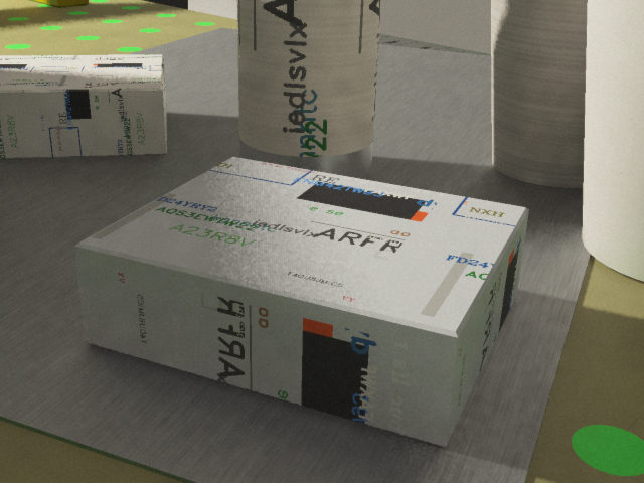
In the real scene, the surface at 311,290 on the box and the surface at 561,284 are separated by 10 centimetres, point to point.
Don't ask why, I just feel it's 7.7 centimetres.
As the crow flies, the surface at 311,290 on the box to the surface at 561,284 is 10 centimetres.
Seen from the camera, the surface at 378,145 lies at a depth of 35.8 centimetres.
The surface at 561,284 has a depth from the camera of 23.7 centimetres.
